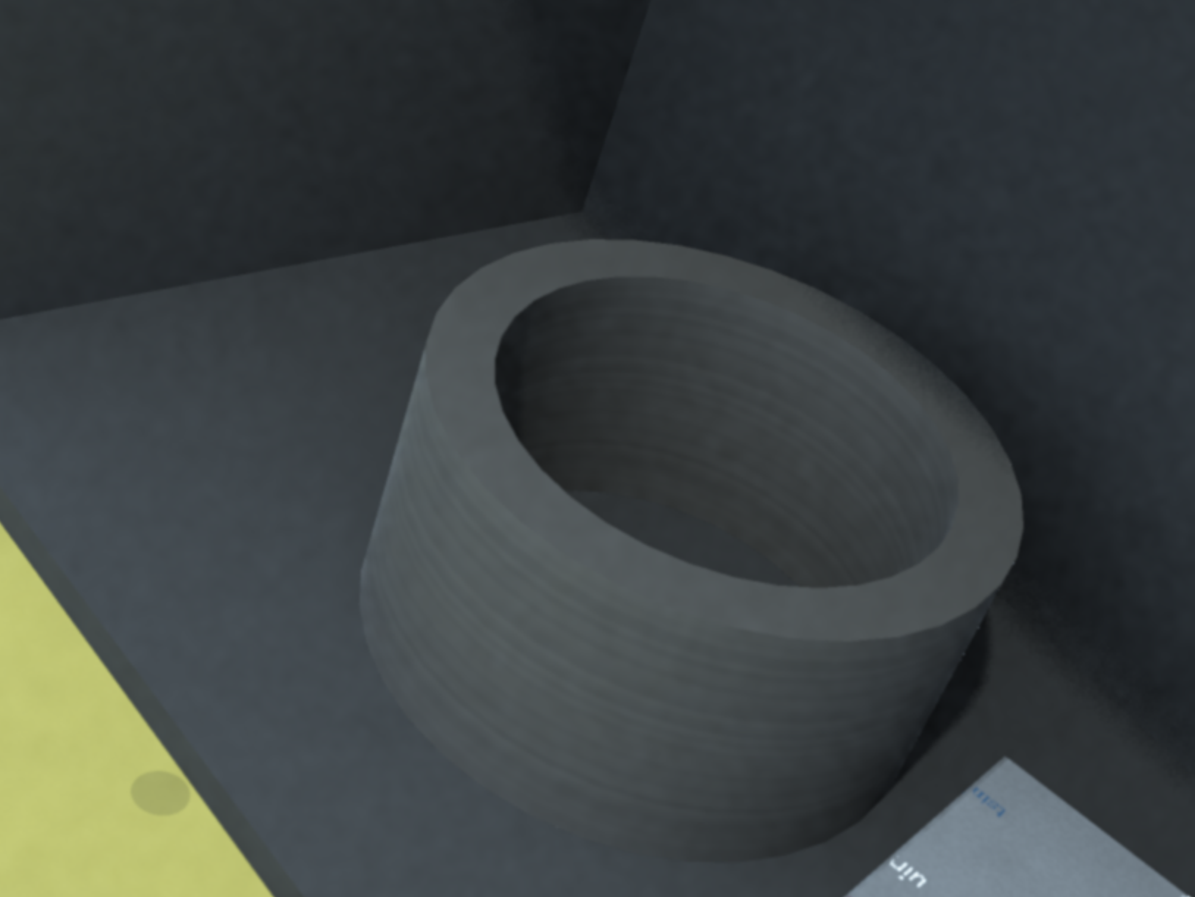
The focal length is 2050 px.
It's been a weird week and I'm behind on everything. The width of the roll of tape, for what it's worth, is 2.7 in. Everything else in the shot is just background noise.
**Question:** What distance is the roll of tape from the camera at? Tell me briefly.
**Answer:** It's 8.5 in away.

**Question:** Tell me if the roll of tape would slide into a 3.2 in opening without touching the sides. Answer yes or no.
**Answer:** Yes

